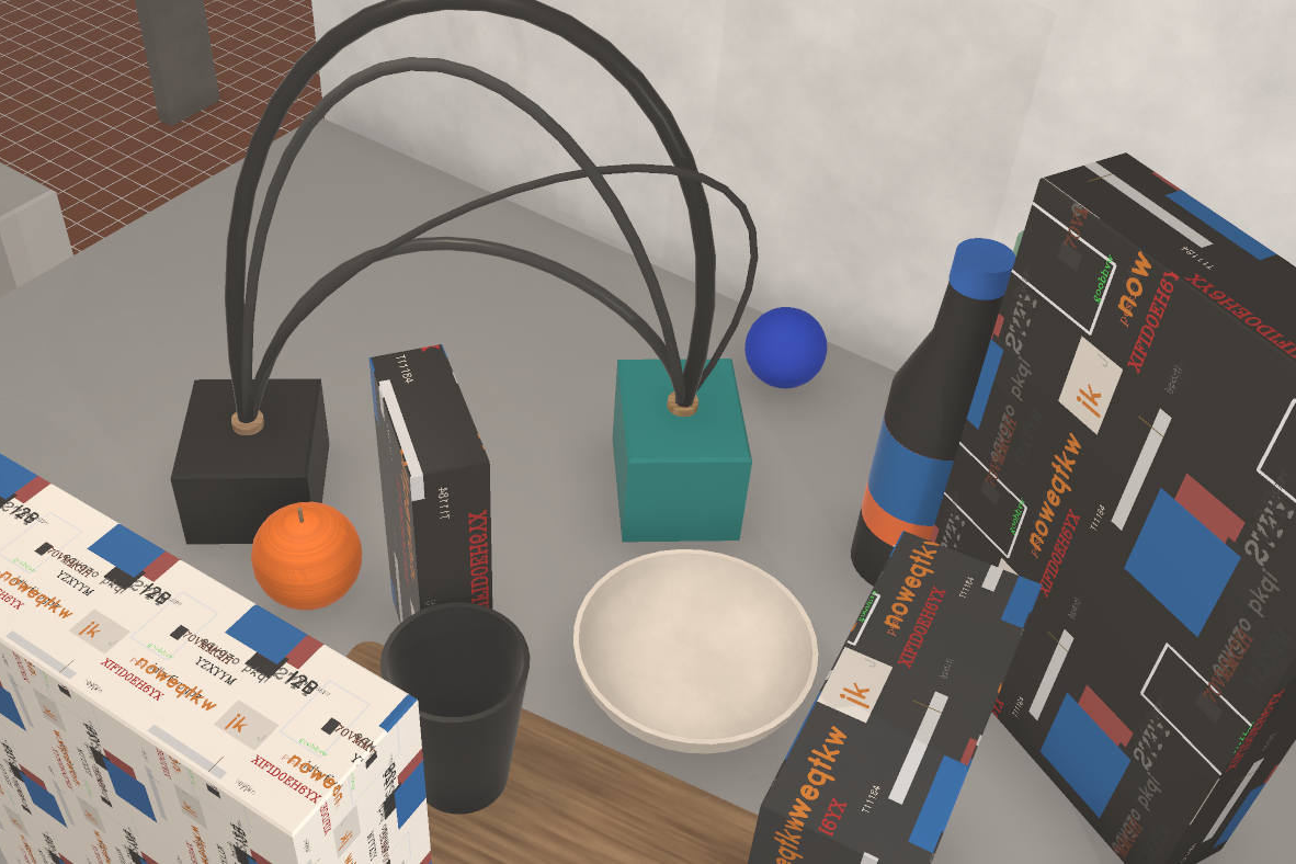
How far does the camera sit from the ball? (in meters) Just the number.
0.924

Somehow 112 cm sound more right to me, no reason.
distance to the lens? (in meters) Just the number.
0.924

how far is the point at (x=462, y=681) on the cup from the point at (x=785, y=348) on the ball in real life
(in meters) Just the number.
0.345

